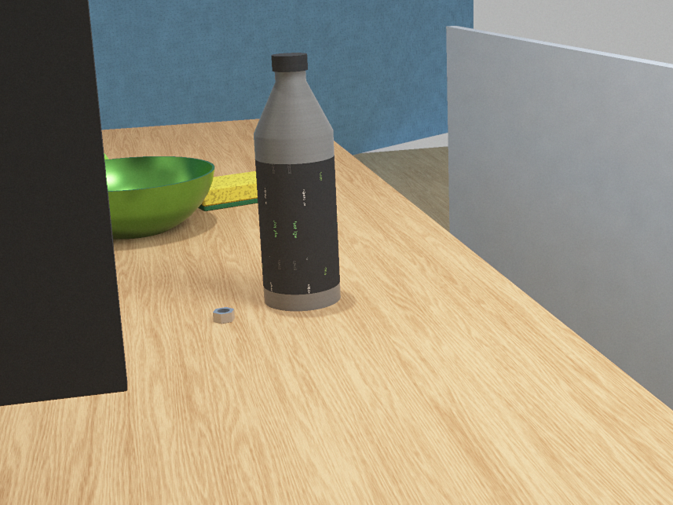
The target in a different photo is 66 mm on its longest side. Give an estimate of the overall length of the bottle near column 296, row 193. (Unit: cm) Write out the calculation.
Depth ≈ 85.5 cm
Opposite edges: (289, 52), (301, 310)
Span in pixels = √((301 - 289)² + (310 - 52)²) = 258 px
Focal length ≈ 1020 px
Physical span = depth × span in pixels / focal length = 85.5 × 258 / 1020 = 21.6 cm
